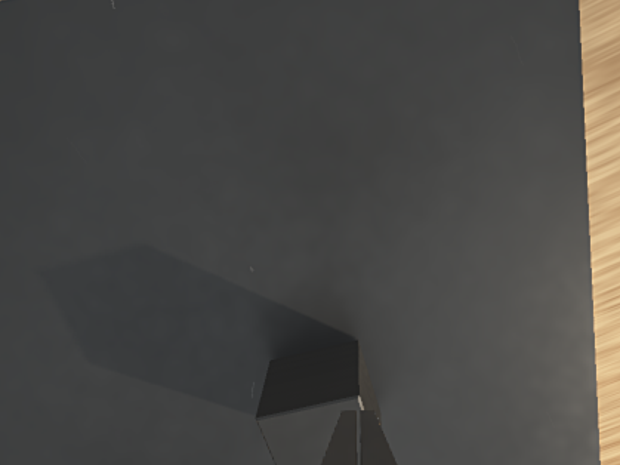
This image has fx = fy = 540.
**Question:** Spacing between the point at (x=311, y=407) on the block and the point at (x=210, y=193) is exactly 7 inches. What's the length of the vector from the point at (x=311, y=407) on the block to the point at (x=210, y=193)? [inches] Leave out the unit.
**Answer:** 7

